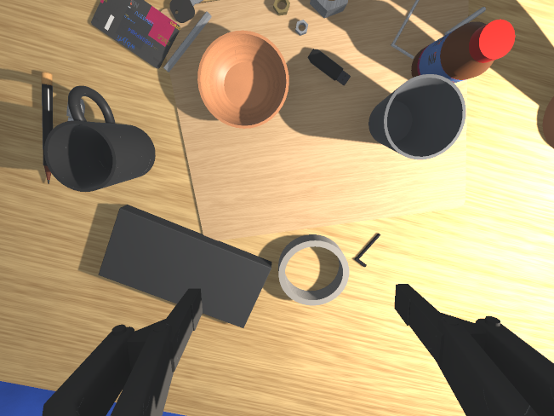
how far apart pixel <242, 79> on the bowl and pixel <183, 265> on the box About 24.1 cm.
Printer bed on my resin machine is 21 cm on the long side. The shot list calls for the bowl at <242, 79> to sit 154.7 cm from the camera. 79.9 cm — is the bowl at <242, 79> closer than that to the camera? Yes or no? Yes.
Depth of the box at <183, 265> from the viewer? About 37.6 cm.
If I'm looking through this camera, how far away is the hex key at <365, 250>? About 39.3 cm.
